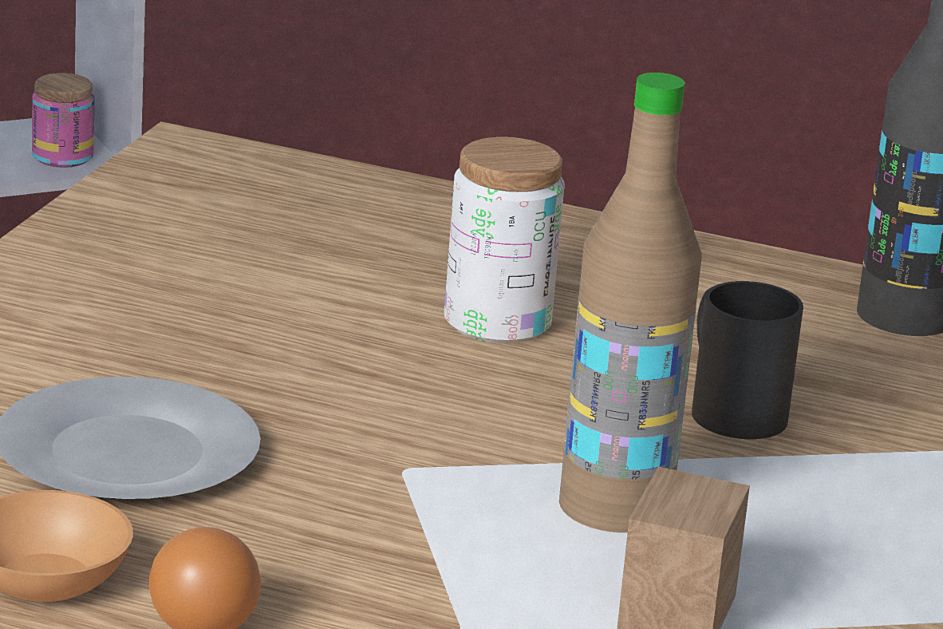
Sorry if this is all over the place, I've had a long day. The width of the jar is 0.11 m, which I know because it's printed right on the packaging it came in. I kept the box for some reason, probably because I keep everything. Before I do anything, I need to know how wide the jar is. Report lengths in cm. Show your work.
Real span ≈ 11.0 cm (your figure)
Answer: 11.0 cm
